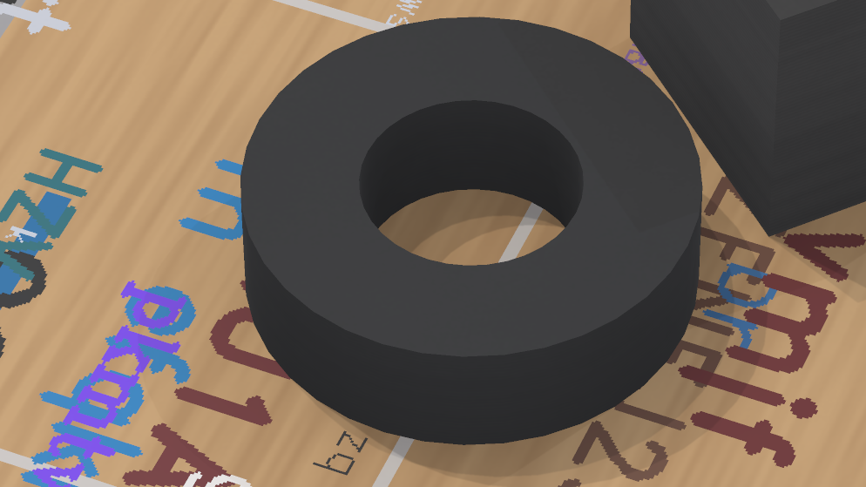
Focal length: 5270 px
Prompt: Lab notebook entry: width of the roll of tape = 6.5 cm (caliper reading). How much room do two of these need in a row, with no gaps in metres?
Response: 0.13

